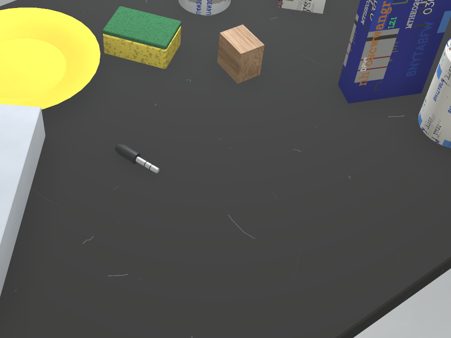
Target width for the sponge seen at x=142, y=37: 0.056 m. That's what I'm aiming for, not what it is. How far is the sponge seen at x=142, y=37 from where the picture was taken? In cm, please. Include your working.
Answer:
Real span: about 6.5 cm
Endpoints: (135, 61), (147, 13)
Span in pixels = sqrt((147 - 135)^2 + (61 - 13)^2) = 49 px
Focal length: about 730 px
Depth = focal length * real span / span in pixels = 730 * 6.5 / 49 = 96.8 cm
